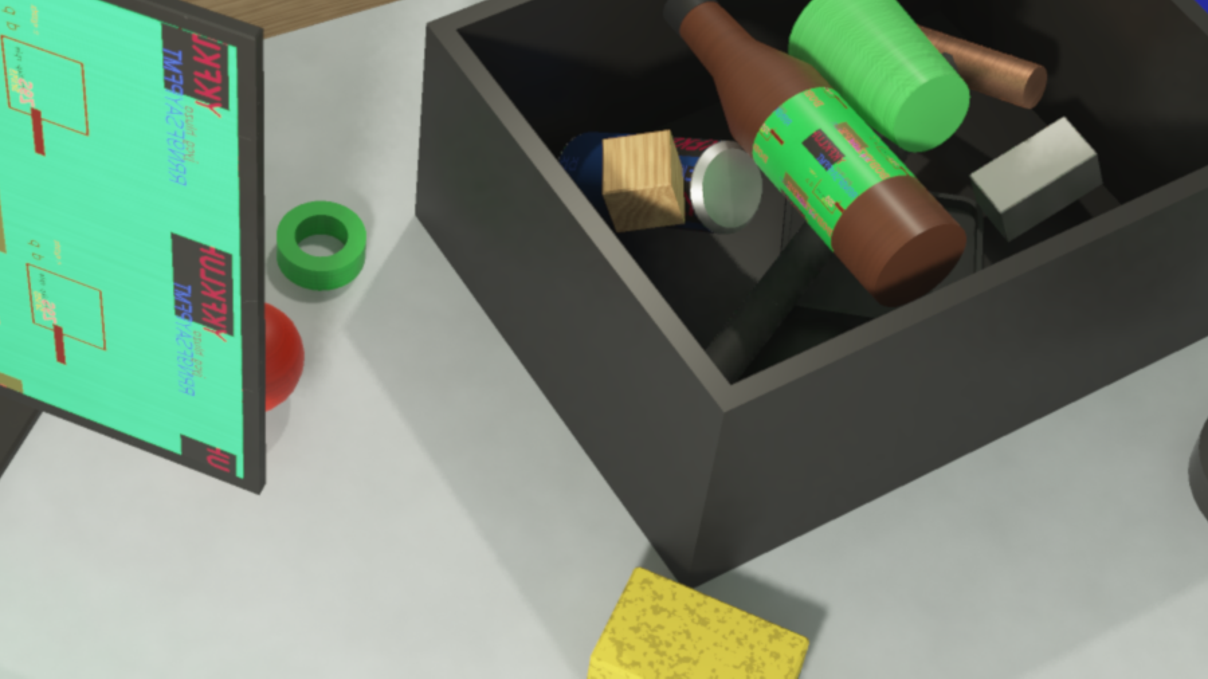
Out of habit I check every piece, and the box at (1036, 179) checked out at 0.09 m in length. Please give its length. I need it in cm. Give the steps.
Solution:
Real size ≈ 9.0 cm (from the question)
So the length is 9.0 cm.
